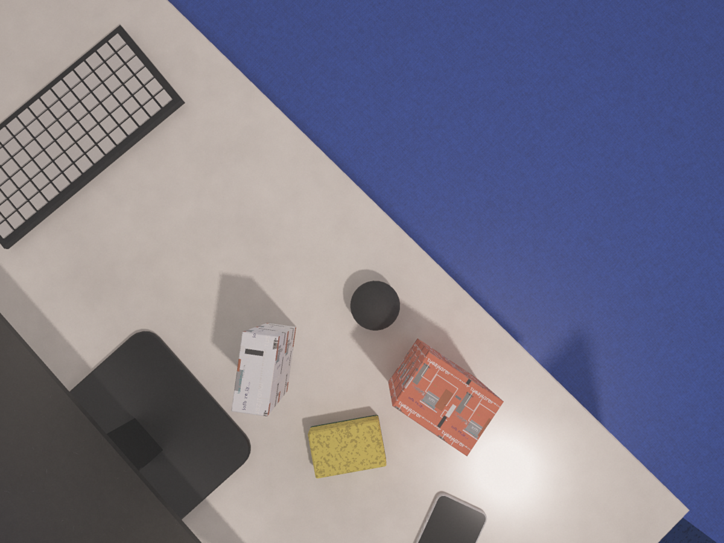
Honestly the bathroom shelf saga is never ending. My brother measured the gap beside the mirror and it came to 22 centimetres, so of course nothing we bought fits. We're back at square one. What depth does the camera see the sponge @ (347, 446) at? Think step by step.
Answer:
True size ≈ 9.0 cm
Endpoints: (311, 452), (382, 440)
Size in pixels = √((382 − 311)² + (452 − 440)²) = 72 px
Focal length ≈ 650 px
Distance from the camera = focal length × true size ÷ size in pixels = 650 × 9.0 ÷ 72 = 81.2 cm
